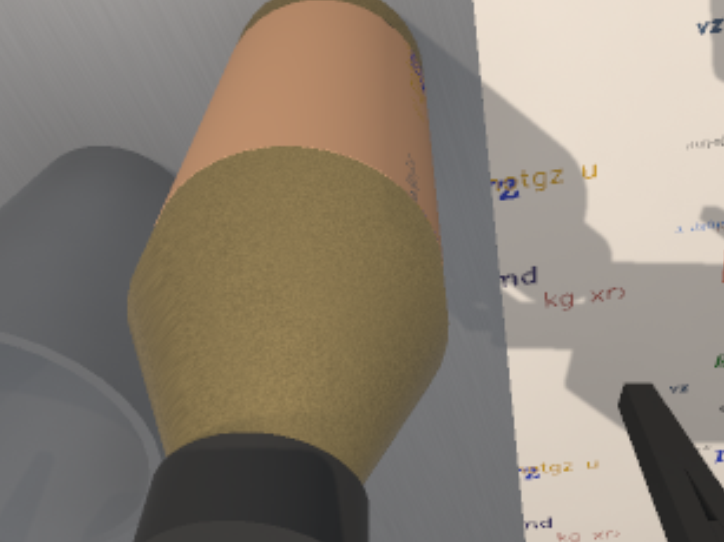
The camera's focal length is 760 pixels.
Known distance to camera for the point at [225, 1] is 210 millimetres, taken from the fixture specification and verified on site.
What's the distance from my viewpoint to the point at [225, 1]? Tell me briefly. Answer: The camera sees the point at [225, 1] at a depth of 210 millimetres.
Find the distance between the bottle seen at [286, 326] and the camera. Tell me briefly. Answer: In camera coordinates, the bottle seen at [286, 326] has a depth of 105 millimetres.
